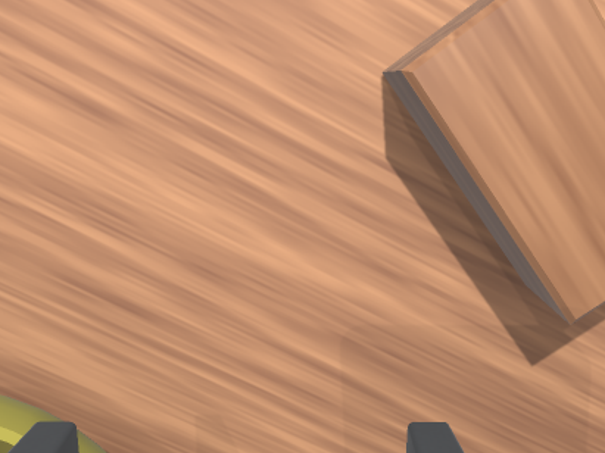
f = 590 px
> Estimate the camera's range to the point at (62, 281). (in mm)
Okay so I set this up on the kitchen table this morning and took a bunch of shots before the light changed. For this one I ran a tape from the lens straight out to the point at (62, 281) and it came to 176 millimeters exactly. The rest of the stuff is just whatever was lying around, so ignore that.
176 millimeters.
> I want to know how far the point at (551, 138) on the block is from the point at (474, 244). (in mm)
48 millimeters.
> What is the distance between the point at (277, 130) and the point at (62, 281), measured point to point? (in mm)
78 millimeters.
